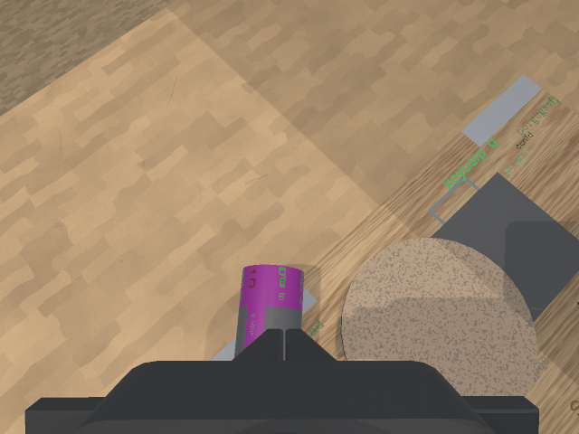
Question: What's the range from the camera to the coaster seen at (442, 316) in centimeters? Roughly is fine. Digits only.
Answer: 22

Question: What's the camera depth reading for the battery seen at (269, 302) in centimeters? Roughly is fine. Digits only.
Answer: 19

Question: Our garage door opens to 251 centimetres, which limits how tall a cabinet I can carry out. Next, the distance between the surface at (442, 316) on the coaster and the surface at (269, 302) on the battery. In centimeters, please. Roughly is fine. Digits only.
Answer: 10

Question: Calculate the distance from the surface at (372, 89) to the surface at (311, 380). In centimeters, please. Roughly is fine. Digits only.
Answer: 25

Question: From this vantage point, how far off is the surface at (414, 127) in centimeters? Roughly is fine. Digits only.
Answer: 26

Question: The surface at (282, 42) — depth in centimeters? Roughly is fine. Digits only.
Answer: 29

